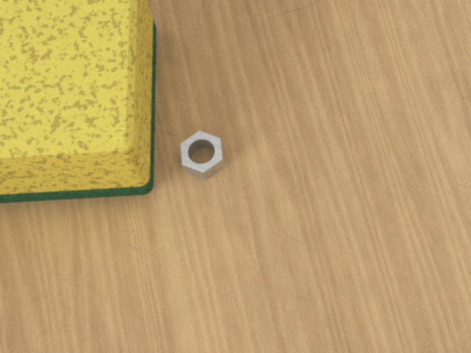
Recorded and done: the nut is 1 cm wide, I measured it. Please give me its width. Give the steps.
Physical size ≈ 1.0 cm (from the question)
So the width is 1.0 cm.
